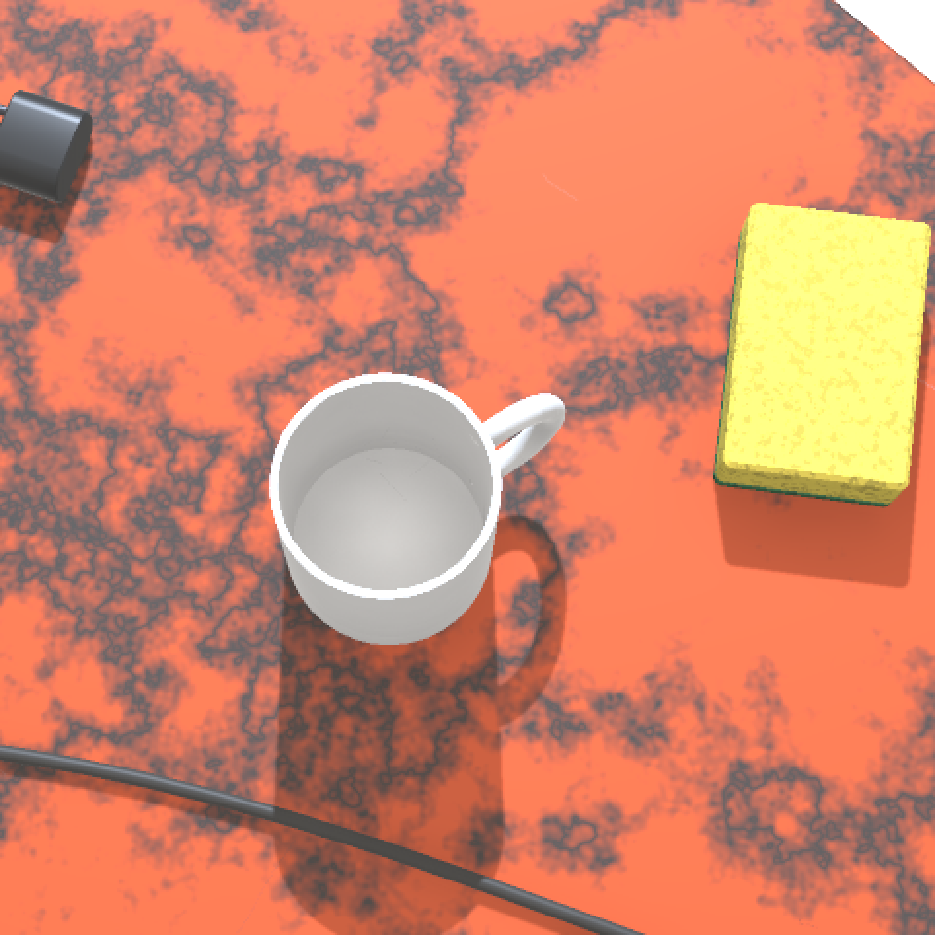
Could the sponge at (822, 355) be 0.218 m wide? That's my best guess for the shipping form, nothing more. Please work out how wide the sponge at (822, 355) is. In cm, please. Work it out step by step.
Distance from the camera ≈ 85.3 cm
Opposite edges: (727, 344), (919, 365)
Size in pixels = √((919 - 727)² + (365 - 344)²) = 193 px
Focal length ≈ 2200 px
Physical size = distance from the camera × size in pixels / focal length = 85.3 × 193 / 2200 = 7.5 cm
